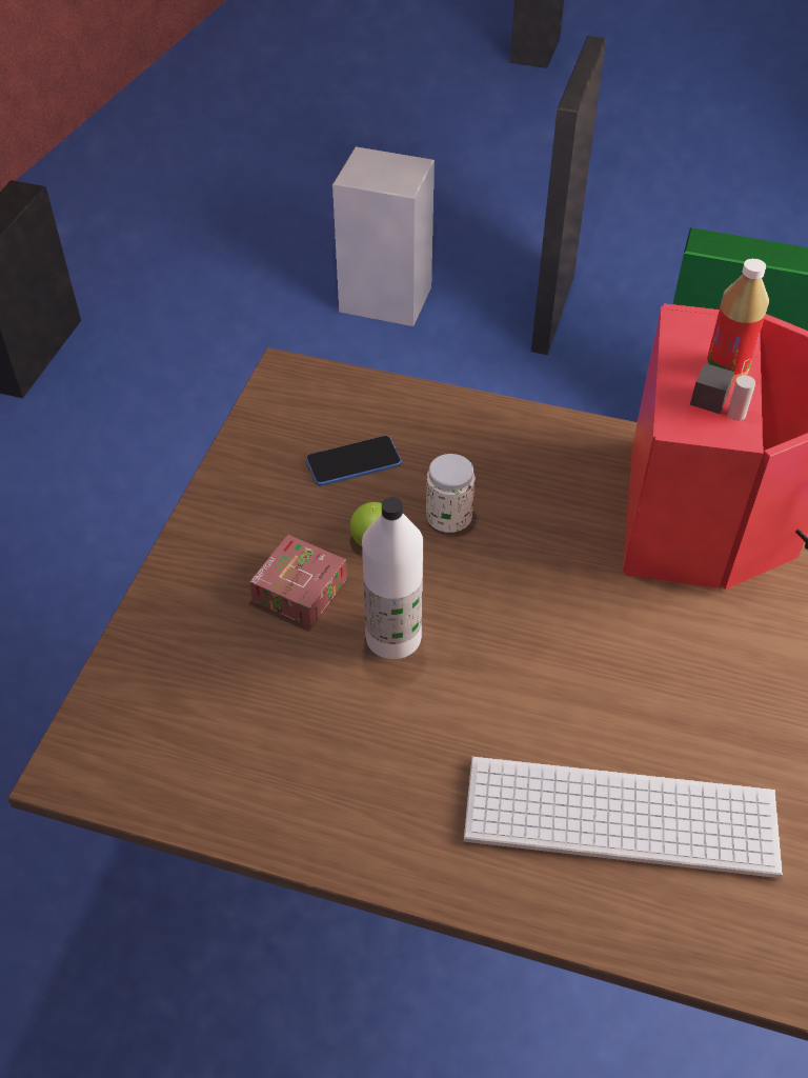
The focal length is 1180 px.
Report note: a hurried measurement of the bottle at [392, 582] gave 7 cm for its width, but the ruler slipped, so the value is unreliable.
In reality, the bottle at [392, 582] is 9 cm wide.
